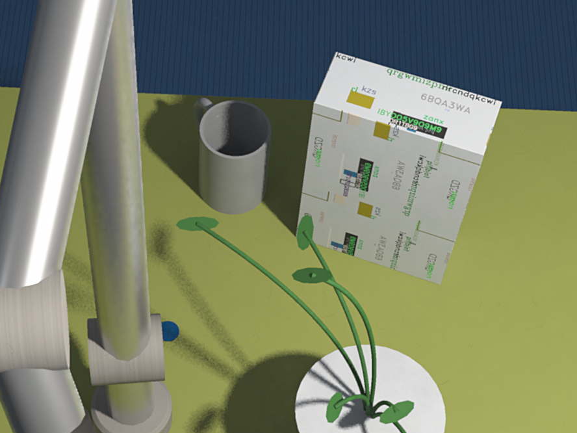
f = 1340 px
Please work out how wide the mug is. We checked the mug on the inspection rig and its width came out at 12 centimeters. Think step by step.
True size = 12.0 cm, as given
There's nothing to calculate: the width is 12.0 cm.
